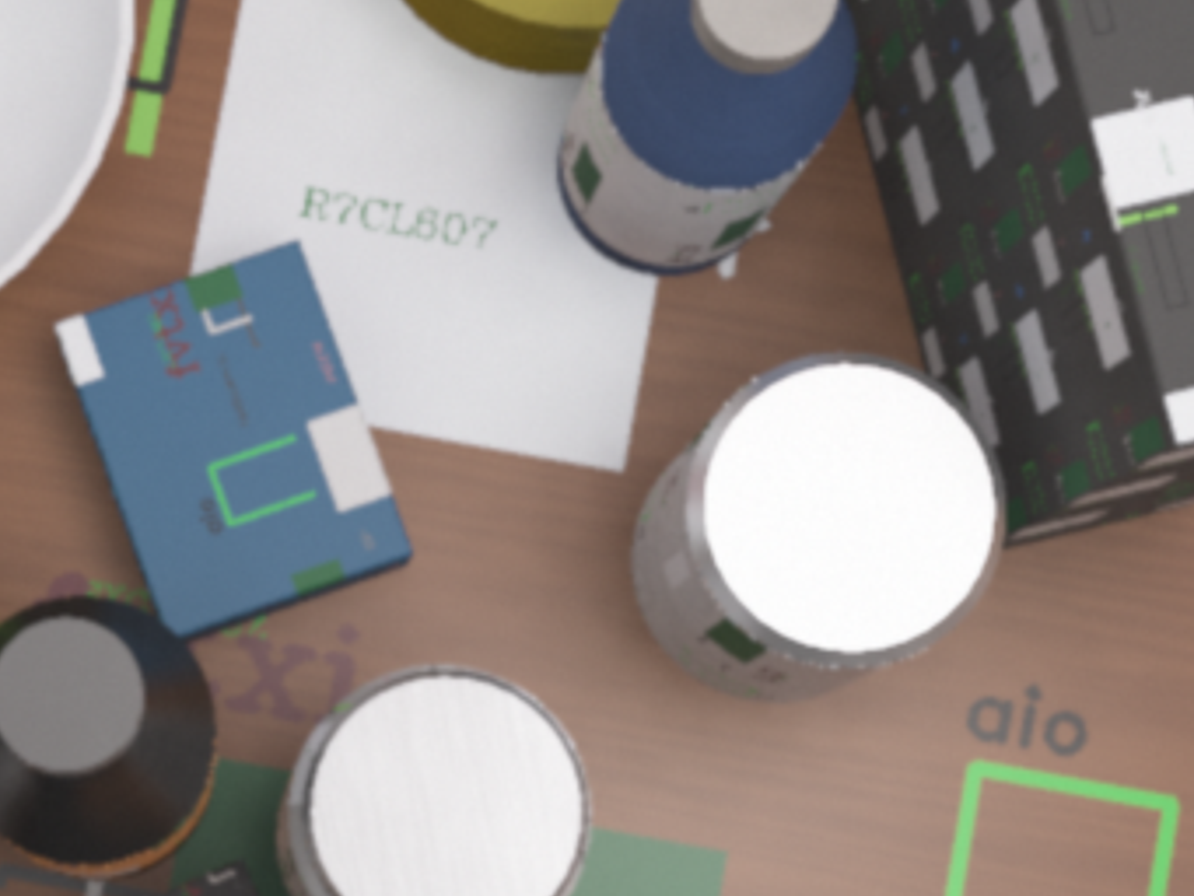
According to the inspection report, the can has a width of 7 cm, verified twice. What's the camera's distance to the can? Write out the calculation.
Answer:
Physical span = 7.0 cm (your figure)
Edge pixels: (747, 391), (884, 666)
Apparent span = √((884 - 747)² + (666 - 391)²) = 307 px
Focal length ≈ 3460 px
Depth = focal length · physical span / apparent span = 3460 · 7.0 / 307 = 78.9 cm
